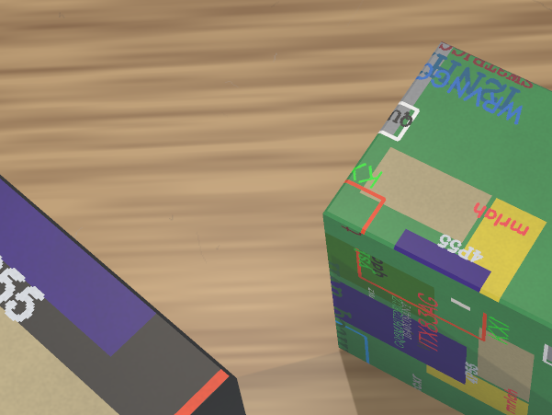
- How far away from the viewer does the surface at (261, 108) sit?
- 50 centimetres.
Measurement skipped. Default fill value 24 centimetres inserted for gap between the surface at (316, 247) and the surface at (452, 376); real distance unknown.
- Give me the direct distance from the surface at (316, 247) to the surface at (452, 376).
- approx 7 centimetres
